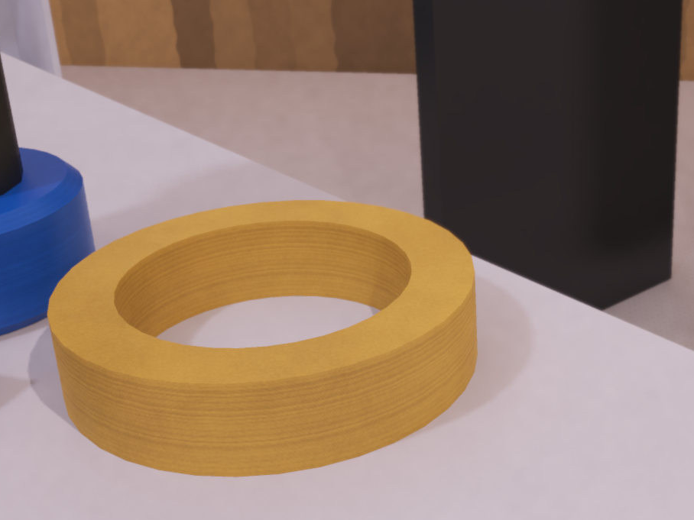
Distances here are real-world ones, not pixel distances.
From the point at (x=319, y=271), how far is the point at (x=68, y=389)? My estimate is 86 millimeters.
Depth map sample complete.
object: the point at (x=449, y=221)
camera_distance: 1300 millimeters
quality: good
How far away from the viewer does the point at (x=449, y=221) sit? According to the information above, 1300 millimeters.
